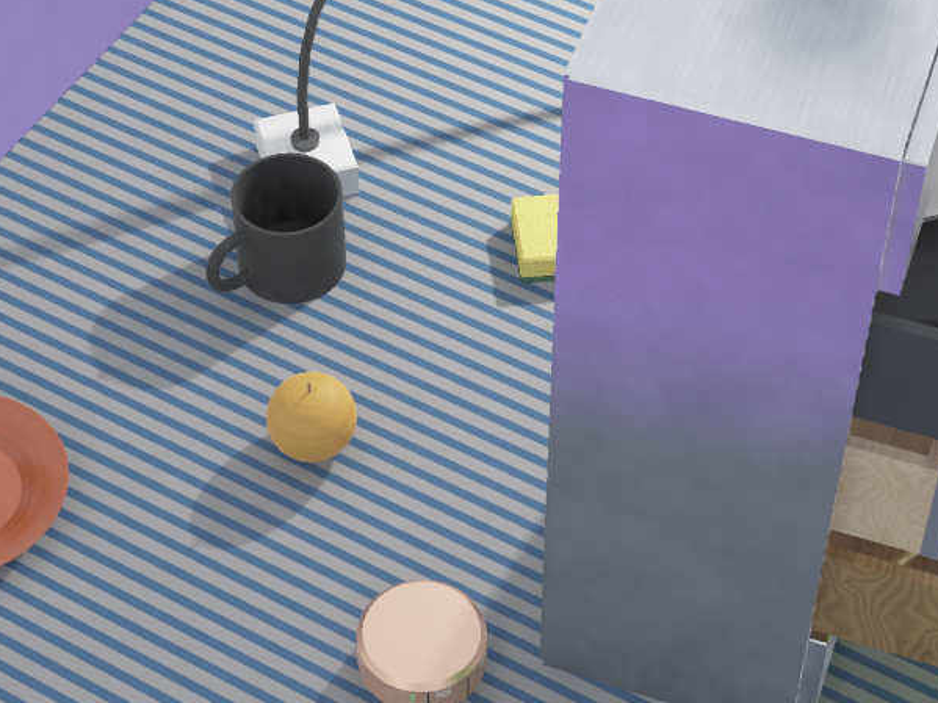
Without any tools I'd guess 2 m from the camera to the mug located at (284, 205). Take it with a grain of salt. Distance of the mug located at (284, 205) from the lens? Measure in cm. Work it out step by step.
True size ≈ 8.3 cm
Opposite edges: (233, 217), (343, 238)
Size in pixels = √((343 - 233)² + (238 - 217)²) = 112 px
Focal length ≈ 2430 px
Depth = focal length · true size / size in pixels = 2430 · 8.3 / 112 = 180.1 cm
